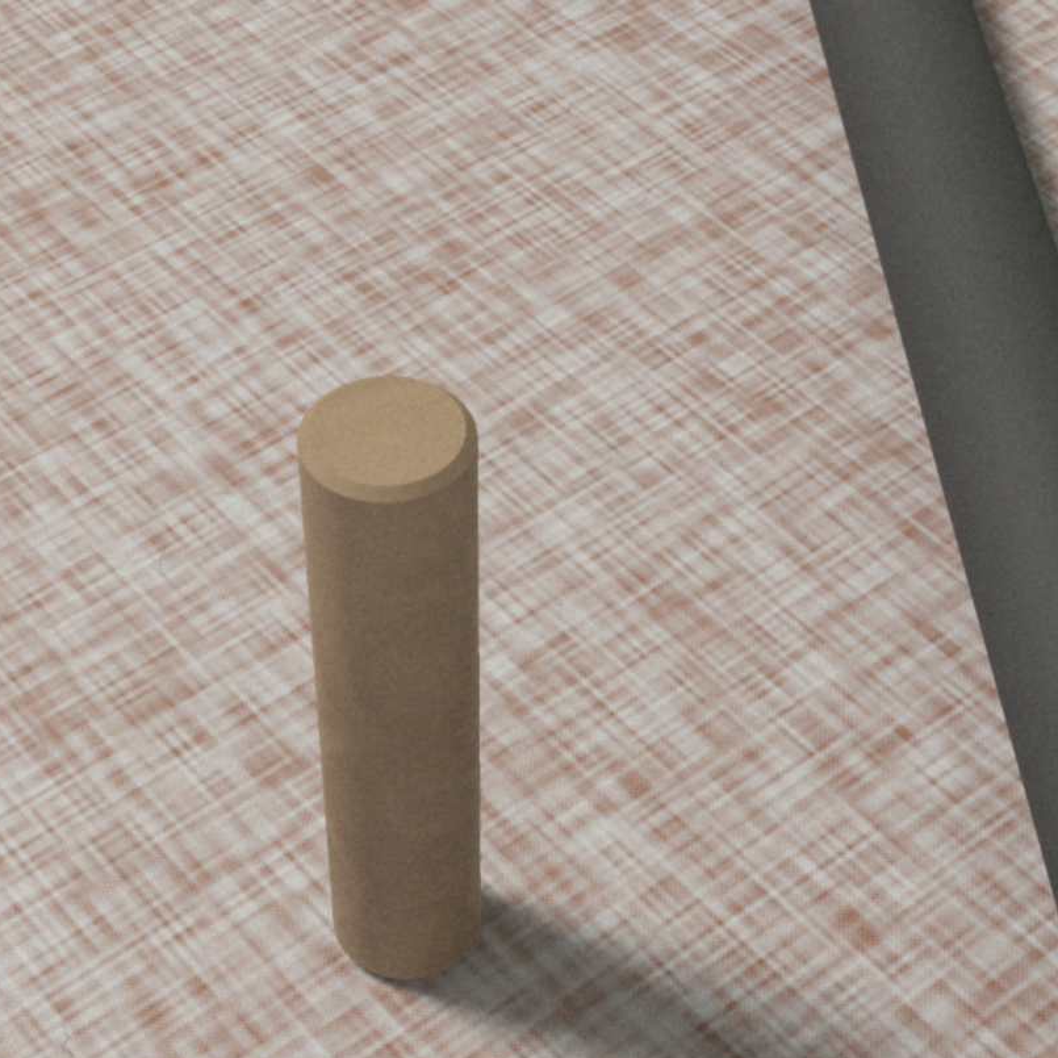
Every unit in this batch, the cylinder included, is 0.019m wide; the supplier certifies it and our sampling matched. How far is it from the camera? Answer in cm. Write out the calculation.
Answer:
Physical size = 1.9 cm (from the question)
Edge pixels: (315, 678), (479, 676)
Size in pixels = sqrt((479 - 315)**2 + (678 - 676)**2) = 164 px
Focal length ~ 2650 px
Distance = focal length * physical size / size in pixels = 2650 * 1.9 / 164 = 30.7 cm
